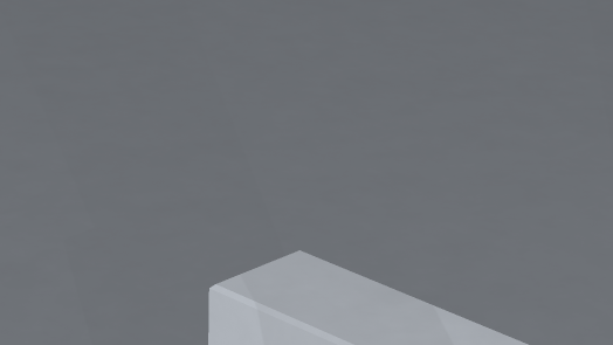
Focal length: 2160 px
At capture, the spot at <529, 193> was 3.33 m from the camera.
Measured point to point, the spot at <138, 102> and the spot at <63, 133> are 0.19 m apart.
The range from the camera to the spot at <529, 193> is 3.33 m.
